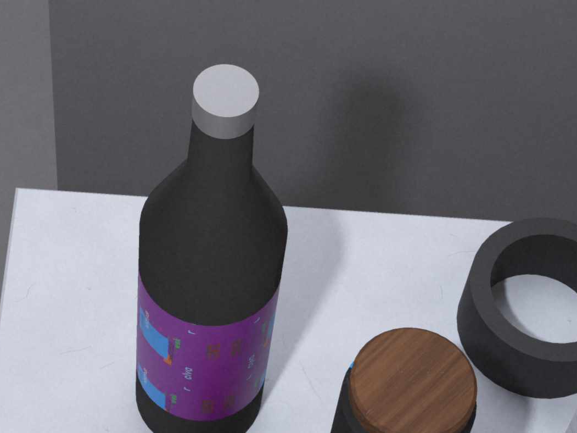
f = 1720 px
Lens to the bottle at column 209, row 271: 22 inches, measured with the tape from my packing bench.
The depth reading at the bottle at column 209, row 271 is 22 inches.
